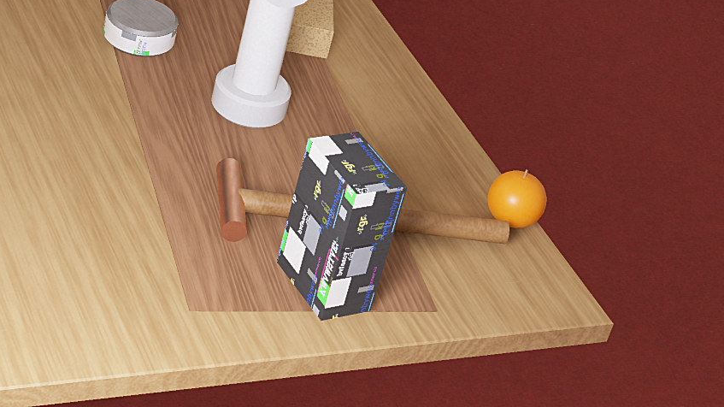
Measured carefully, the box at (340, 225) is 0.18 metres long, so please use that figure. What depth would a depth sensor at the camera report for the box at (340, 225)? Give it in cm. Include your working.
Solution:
Real span = 18.0 cm (as stated)
Edges: (318, 316), (364, 138)
Span in pixels = sqrt((364 - 318)^2 + (316 - 138)^2) = 184 px
Focal length ≈ 1840 px
Depth = focal length * real span / span in pixels = 1840 * 18.0 / 184 = 180.0 cm
